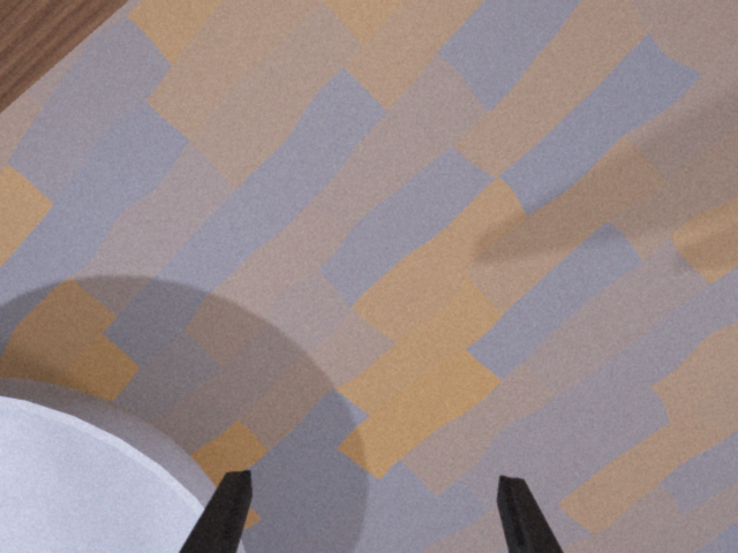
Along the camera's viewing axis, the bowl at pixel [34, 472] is 205 mm out.
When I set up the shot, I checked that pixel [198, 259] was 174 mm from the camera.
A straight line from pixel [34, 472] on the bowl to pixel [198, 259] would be 97 mm long.
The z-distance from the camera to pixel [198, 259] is 174 mm.
